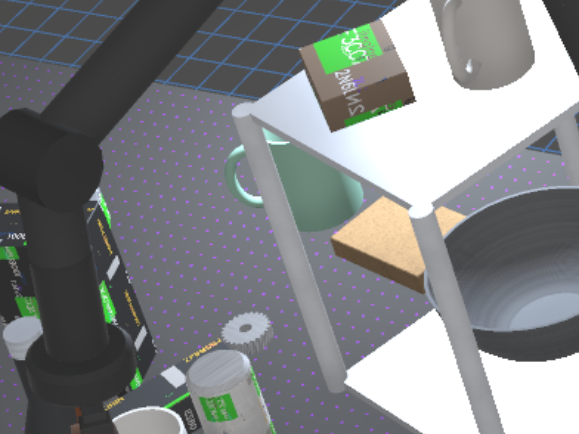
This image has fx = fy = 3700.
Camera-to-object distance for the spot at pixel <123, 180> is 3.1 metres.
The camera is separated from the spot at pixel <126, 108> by 2.17 metres.
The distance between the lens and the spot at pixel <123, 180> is 3.1 metres.
